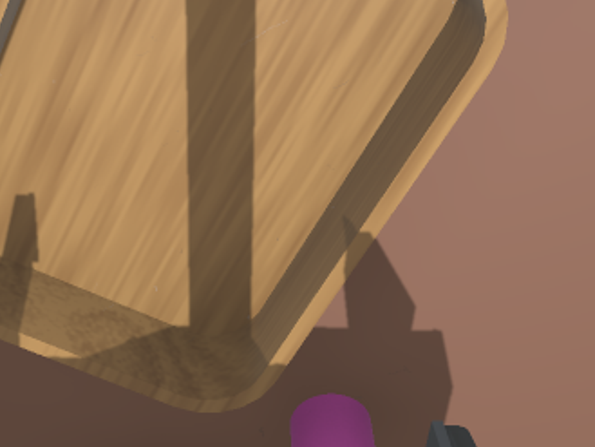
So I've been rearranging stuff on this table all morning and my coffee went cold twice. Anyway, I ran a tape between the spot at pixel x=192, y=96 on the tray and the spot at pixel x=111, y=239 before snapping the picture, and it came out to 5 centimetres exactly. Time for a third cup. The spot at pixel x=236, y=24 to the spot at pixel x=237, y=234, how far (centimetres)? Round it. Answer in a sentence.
I get 6 centimetres.
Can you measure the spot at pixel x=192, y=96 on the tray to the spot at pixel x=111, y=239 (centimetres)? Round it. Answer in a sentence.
It's 5 centimetres.
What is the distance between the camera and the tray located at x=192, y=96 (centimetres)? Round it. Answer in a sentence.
The depth is 23 centimetres.
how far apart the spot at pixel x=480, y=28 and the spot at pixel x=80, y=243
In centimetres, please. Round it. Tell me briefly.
Straight line: 12 centimetres.
